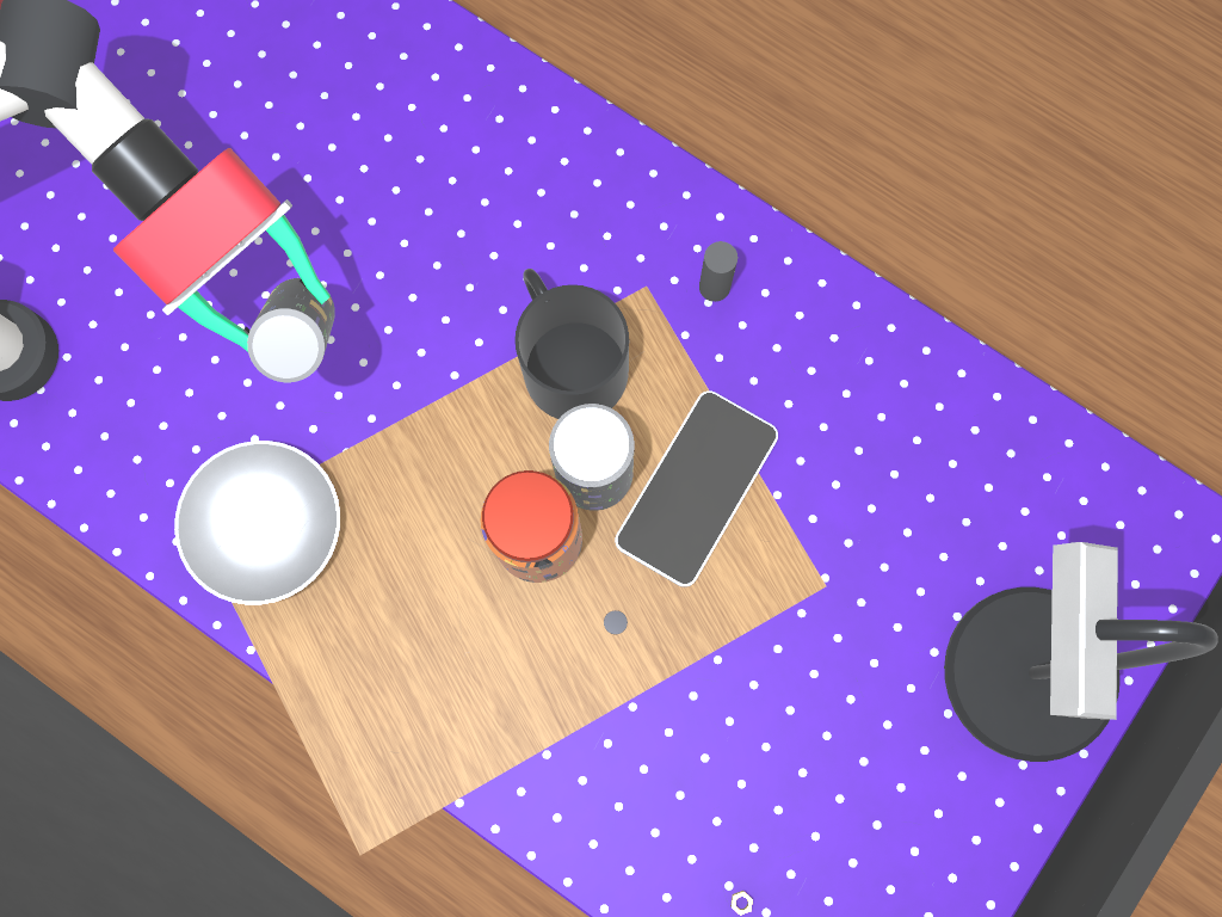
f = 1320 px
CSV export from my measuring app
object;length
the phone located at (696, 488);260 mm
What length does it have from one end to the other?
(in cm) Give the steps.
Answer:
Actual span ≈ 26.0 cm (your figure)
There's nothing to calculate: the length is 26.0 cm.
